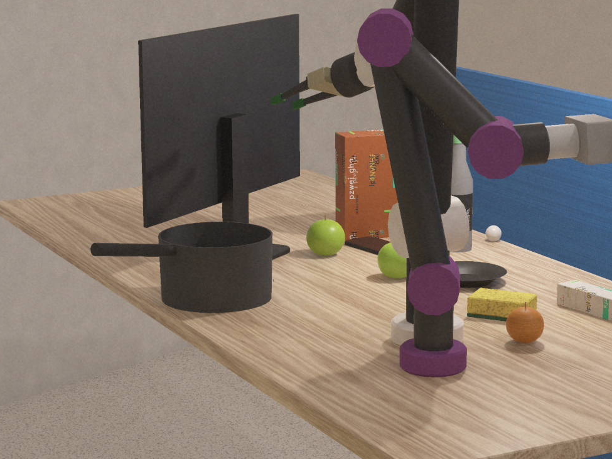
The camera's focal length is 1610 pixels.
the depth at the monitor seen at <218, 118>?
3.02 m.
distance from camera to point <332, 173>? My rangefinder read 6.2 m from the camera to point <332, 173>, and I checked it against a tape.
6.2 m.
